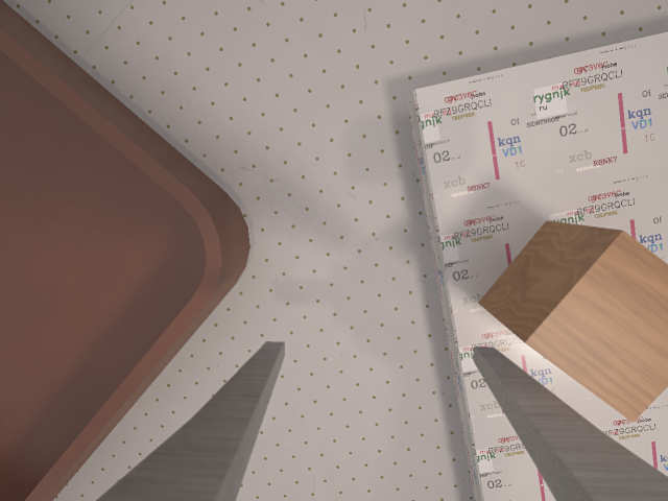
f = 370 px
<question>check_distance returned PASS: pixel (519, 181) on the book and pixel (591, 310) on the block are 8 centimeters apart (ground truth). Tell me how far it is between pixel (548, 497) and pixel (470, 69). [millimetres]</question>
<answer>263 mm</answer>
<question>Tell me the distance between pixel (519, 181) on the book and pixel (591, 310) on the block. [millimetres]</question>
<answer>80 mm</answer>
